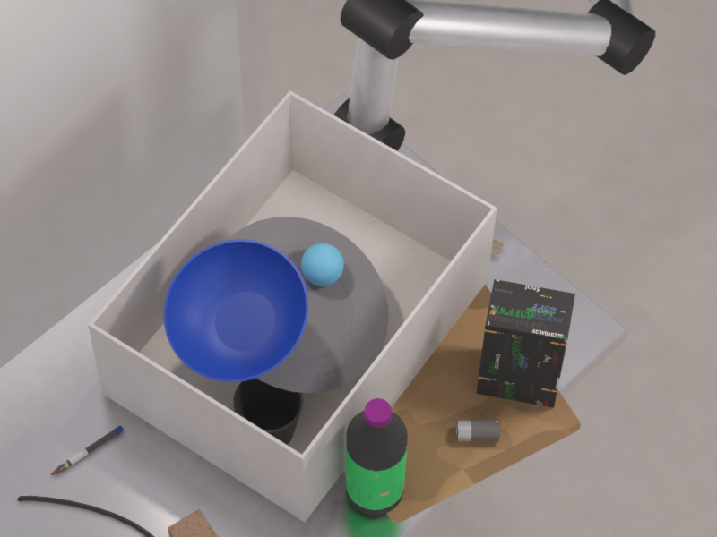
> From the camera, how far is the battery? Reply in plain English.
Maybe 8.1ft.
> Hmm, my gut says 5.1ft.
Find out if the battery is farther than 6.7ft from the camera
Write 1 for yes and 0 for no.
1
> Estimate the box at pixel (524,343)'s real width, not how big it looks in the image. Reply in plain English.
Around 0.3ft, I'd say.
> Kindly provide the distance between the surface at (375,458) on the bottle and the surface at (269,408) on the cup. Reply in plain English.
About 0.7ft.
